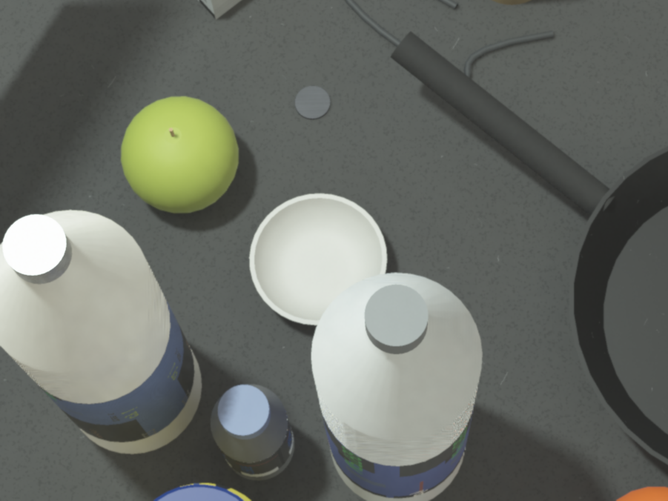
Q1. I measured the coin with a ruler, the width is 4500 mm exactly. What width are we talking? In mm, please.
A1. About 25 mm, going by the photo. Is 4500 mm a typo?

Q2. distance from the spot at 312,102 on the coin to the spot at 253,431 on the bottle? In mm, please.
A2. 275 mm

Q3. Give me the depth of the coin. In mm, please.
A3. 1139 mm

